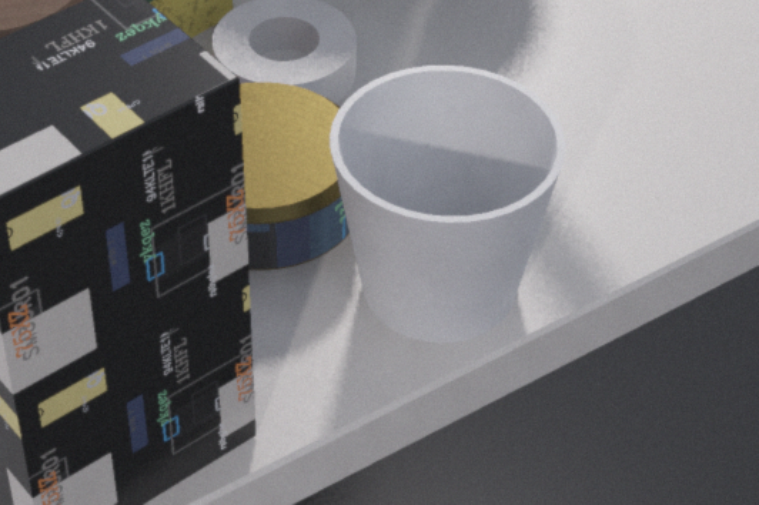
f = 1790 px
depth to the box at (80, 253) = 54.2 cm
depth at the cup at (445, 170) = 71.8 cm
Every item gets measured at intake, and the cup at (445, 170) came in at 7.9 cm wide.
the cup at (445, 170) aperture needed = 7.9 cm
